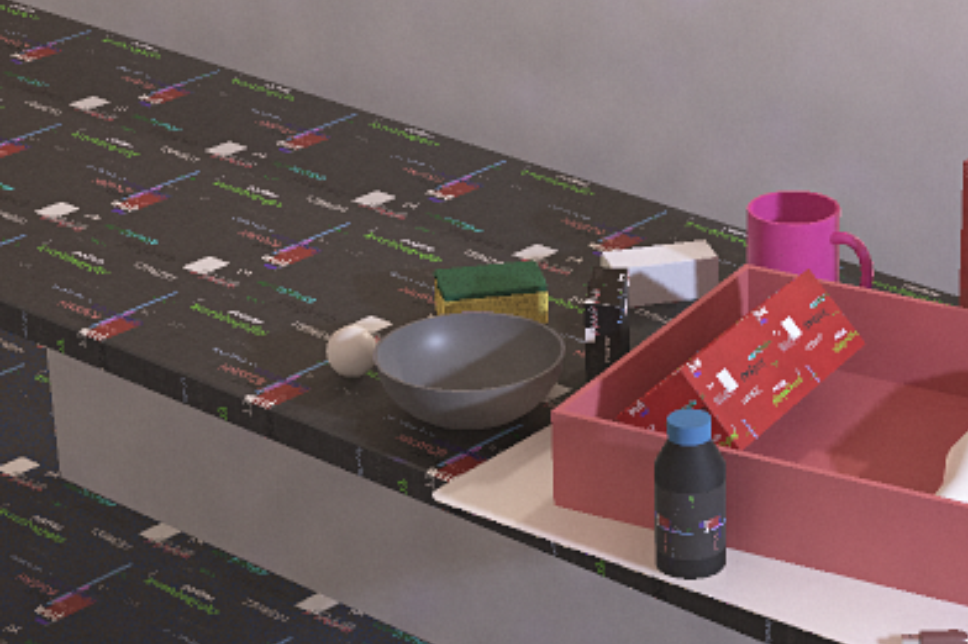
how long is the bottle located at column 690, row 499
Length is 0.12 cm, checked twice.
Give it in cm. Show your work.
0.12 cm can't be right, so I'll go by the picture.
Depth: about 202.7 cm
Edge pixels: (690, 410), (690, 578)
Apparent span = 578 - 410 = 168 px
Focal length: about 2980 px
Physical span = depth * apparent span / focal length = 202.7 * 168 / 2980 = 11.4 cm
